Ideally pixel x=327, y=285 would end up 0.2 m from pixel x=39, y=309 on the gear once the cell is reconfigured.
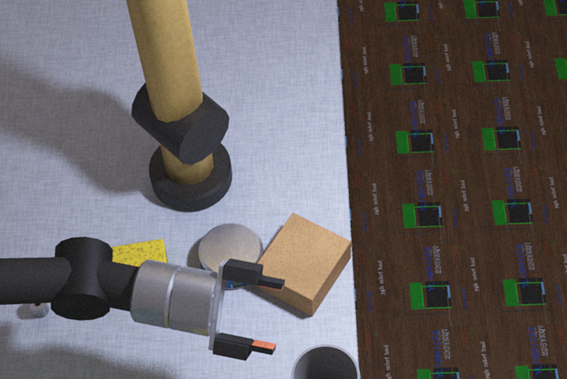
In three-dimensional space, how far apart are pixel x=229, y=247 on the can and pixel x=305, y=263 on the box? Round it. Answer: roughly 0.1 m
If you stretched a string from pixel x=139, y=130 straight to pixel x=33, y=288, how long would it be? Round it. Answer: The distance is about 0.4 m.
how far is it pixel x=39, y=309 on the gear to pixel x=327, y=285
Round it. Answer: Somewhere around 0.4 m.
